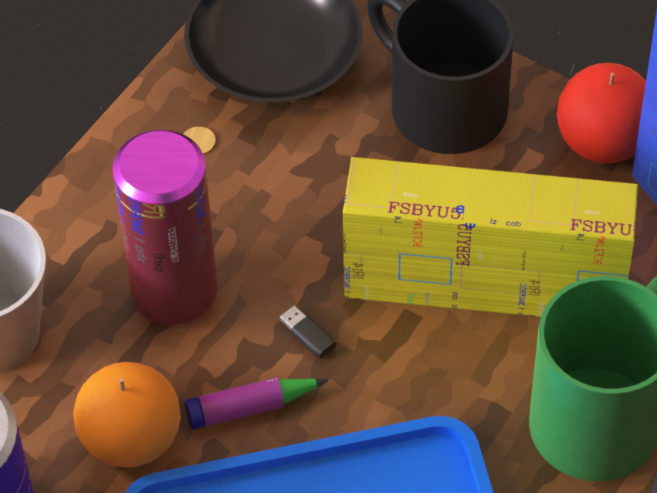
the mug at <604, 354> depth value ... 1.43 meters
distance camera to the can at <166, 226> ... 1.37 meters
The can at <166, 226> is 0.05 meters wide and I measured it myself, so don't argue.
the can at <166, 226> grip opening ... 0.05 meters
